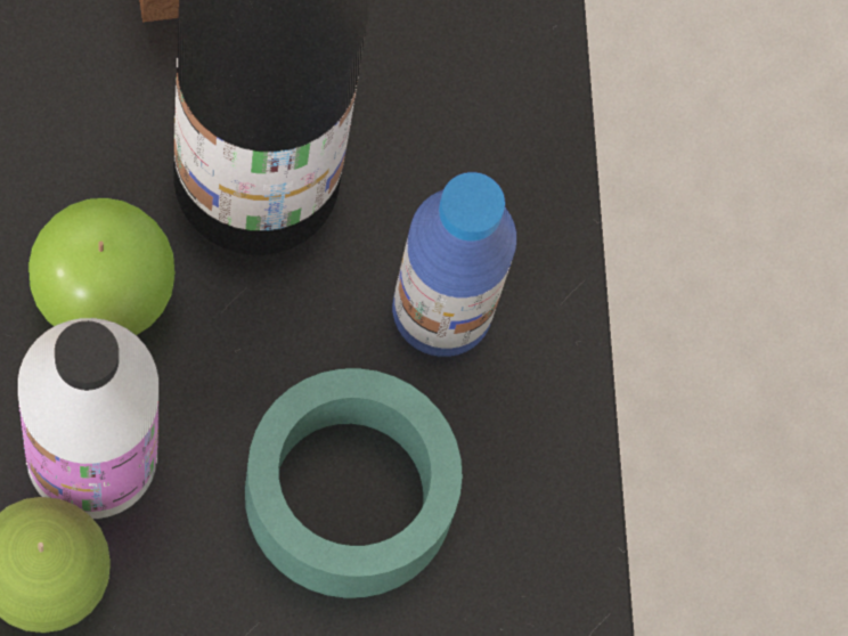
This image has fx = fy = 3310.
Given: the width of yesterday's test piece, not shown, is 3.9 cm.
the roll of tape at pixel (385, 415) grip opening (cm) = 11
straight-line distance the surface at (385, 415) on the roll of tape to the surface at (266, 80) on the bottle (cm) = 24
